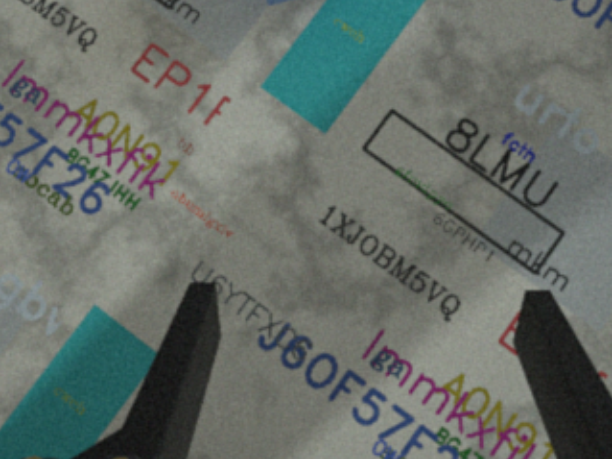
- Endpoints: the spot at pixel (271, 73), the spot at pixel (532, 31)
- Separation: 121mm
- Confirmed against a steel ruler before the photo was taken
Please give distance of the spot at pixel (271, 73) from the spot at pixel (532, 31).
121mm.
